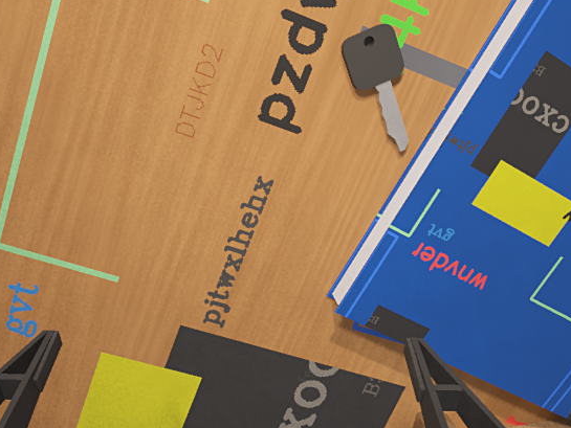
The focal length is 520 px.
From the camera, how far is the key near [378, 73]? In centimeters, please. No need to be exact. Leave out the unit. 20
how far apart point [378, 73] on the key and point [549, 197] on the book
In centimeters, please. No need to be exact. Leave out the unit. 8
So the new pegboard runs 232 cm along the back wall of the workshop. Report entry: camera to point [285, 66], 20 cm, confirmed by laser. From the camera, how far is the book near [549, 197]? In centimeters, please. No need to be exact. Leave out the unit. 22
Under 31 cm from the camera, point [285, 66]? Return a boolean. True
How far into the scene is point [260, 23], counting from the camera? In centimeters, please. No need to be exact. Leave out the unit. 19
